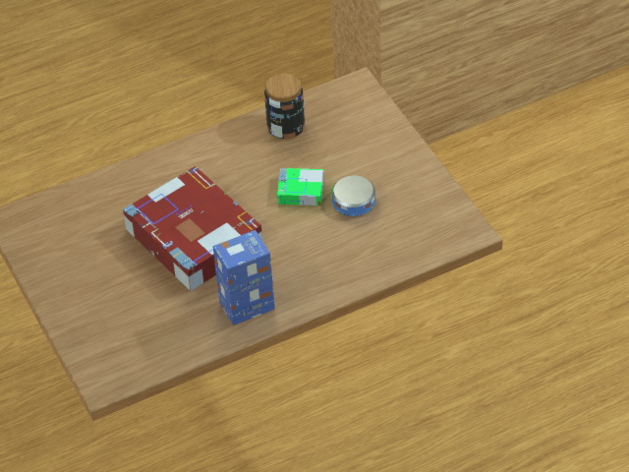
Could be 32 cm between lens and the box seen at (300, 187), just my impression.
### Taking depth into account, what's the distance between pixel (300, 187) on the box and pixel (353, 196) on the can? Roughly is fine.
Around 11 cm

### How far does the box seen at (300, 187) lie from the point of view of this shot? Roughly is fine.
Around 395 cm

